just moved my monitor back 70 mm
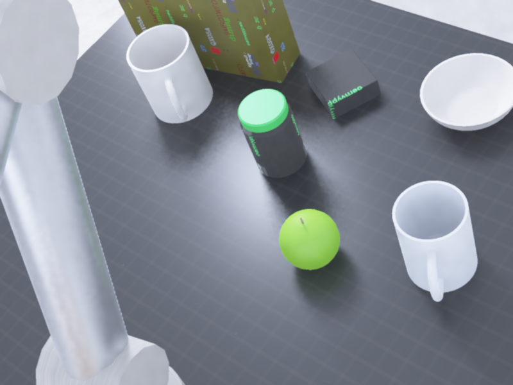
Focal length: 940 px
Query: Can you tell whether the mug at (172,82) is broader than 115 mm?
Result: No
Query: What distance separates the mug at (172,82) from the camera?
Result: 1282 mm
